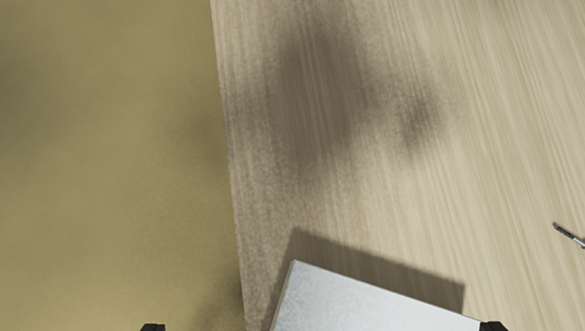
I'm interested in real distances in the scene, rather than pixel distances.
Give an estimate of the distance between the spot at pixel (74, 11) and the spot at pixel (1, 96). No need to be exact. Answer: 3 in.
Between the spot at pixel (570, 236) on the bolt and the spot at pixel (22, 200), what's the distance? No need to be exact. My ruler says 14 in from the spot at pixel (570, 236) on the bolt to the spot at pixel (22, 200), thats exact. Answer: 14 in.
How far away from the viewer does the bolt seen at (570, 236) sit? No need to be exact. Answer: 11 in.
